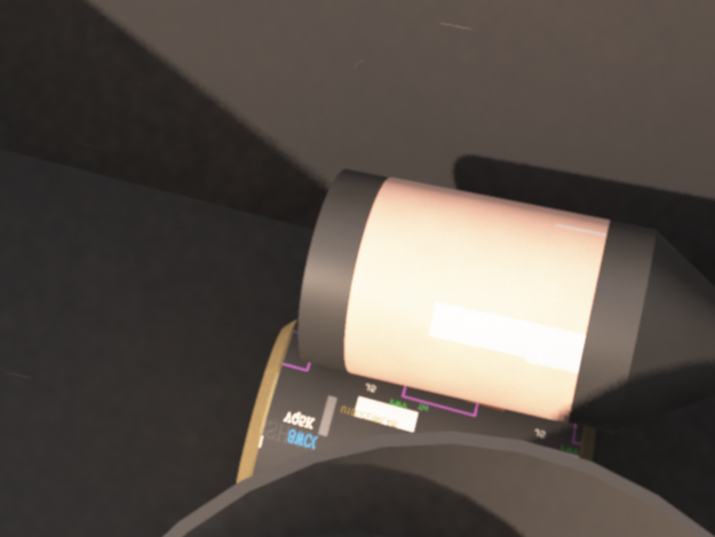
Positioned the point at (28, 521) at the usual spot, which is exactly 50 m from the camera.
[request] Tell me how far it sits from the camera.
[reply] About 50.5 centimeters, going by the photo. Is 50 m a typo?
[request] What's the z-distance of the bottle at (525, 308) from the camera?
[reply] 41 centimeters
